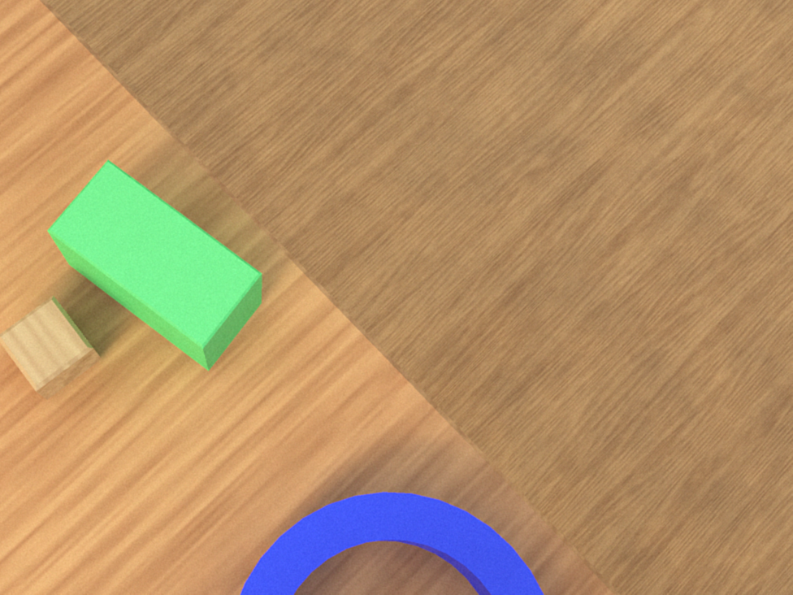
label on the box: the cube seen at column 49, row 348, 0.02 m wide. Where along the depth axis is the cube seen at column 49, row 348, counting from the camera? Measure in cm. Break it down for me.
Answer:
Actual size = 2.0 cm (your figure)
Endpoints: (19, 369), (76, 326)
Size in the image = sqrt((76 - 19)**2 + (369 - 326)**2) = 71 px
Focal length ~ 1130 px
Depth = focal length * actual size / size in the image = 1130 * 2.0 / 71 = 31.8 cm
